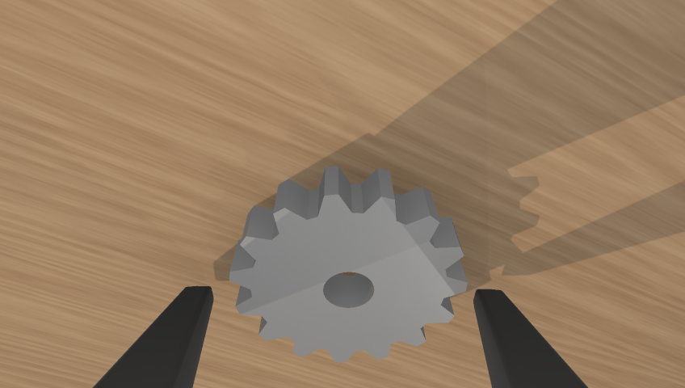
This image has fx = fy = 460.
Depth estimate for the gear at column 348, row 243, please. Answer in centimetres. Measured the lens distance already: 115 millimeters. 11.5cm.
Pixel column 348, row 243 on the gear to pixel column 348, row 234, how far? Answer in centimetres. 0.3cm.
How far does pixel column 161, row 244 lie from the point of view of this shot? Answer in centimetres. 13.1cm.
